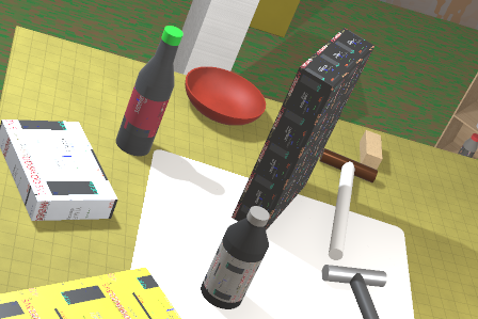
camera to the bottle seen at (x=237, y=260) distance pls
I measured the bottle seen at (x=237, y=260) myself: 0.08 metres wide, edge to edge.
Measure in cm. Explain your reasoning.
Actual size ≈ 8.0 cm (as stated)
Edge pixels: (219, 247), (258, 266)
Size in the image = √((258 - 219)² + (266 - 247)²) = 43 px
Focal length ≈ 1040 px
Depth = focal length · actual size / size in the image = 1040 · 8.0 / 43 = 193.5 cm
